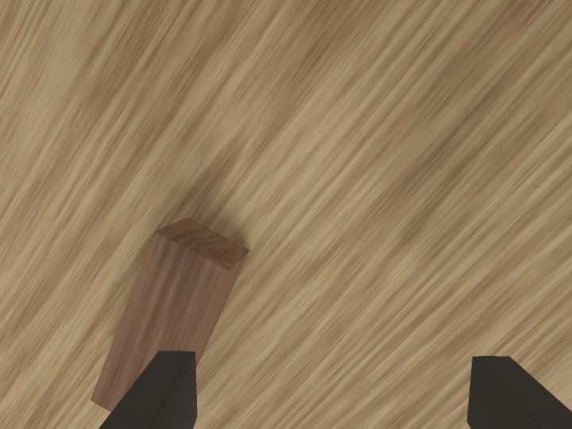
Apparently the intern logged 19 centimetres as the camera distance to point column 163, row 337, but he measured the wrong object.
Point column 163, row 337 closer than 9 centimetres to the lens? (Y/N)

N

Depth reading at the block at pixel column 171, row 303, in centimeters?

14.1

